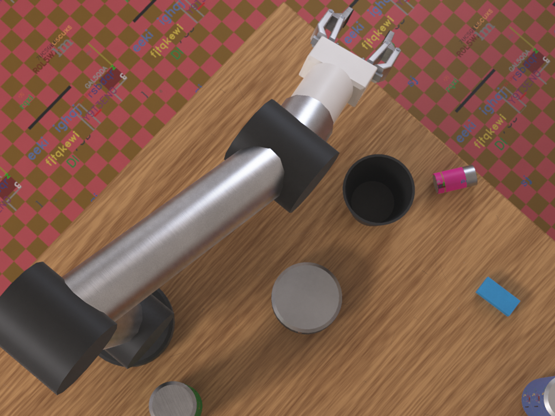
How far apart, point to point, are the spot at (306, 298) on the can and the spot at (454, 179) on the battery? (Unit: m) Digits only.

0.234

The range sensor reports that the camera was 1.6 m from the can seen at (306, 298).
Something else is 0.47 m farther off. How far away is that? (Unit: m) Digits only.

2.07

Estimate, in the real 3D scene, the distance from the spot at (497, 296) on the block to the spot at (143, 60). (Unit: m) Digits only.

0.964

